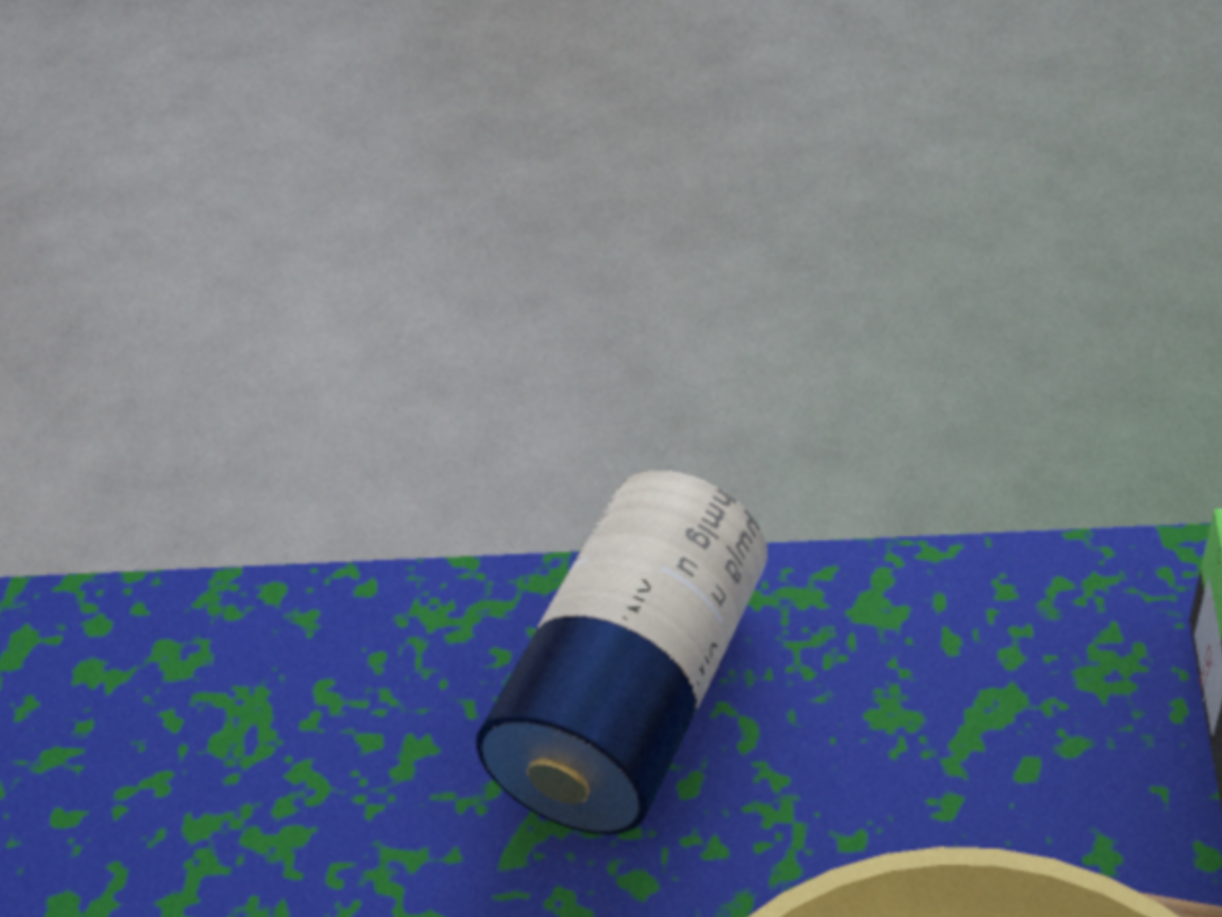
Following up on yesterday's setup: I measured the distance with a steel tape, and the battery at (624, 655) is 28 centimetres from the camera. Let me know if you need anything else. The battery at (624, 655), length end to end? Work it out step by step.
Depth = 28.0 cm (your figure)
Opposite edges: (538, 815), (722, 493)
Size in the image = sqrt((722 - 538)**2 + (815 - 493)**2) = 371 px
Focal length ~ 1800 px
Real size = depth * size in the image / focal length = 28.0 * 371 / 1800 = 5.8 cm
